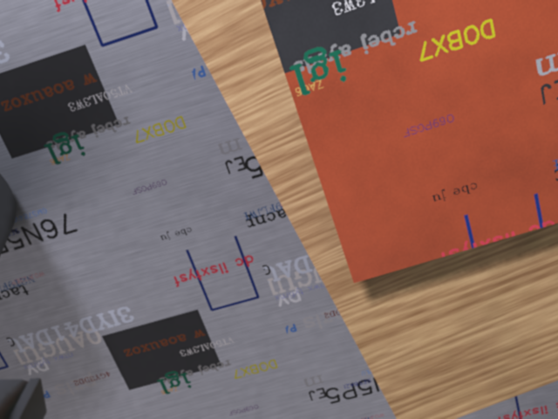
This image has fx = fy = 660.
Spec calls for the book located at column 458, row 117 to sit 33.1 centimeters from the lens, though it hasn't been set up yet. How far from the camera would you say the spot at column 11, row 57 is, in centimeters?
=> The camera is separated from the spot at column 11, row 57 by 31.6 centimeters.
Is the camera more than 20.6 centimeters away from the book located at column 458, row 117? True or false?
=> true
